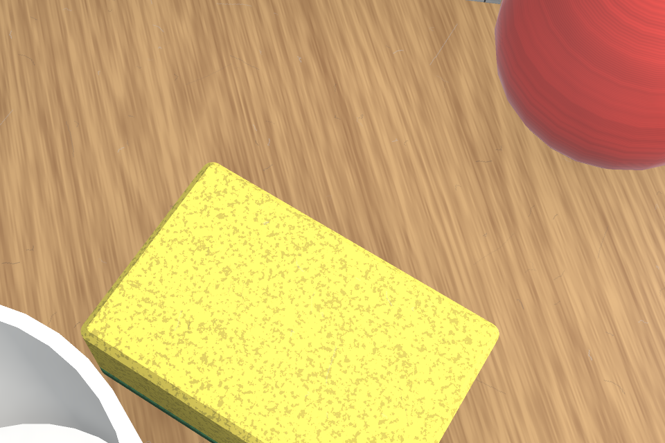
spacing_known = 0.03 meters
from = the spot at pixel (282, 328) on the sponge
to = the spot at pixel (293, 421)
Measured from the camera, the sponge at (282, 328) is 0.326 meters away.
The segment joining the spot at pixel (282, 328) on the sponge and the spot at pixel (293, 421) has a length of 0.03 meters.
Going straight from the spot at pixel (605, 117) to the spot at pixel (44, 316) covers 0.21 meters.
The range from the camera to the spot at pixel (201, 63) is 0.416 meters.
